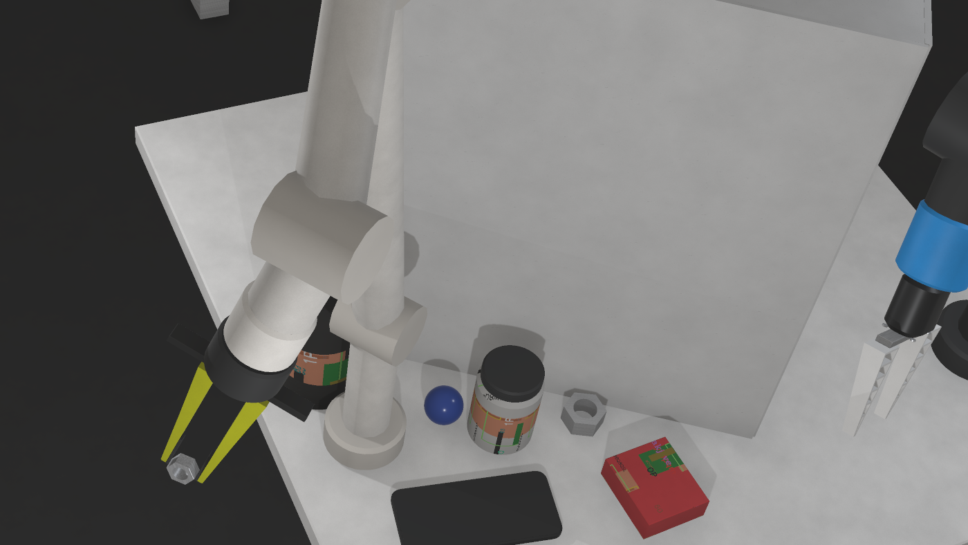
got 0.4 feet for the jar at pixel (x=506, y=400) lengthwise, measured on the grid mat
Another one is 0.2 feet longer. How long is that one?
That comes to 0.6 feet.
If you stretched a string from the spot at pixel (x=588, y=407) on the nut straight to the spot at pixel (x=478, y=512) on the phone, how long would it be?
It comes to 0.6 feet.
